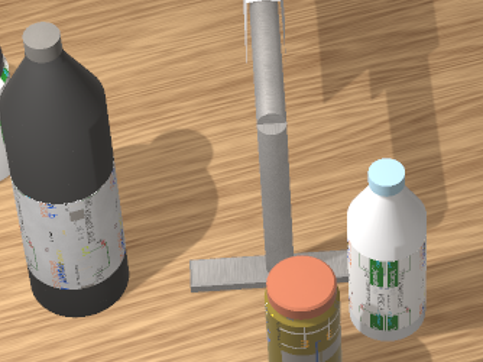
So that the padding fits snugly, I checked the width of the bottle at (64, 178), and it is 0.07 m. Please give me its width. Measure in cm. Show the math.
Actual size: about 7.0 cm (from the question)
So the width is 7.0 cm.
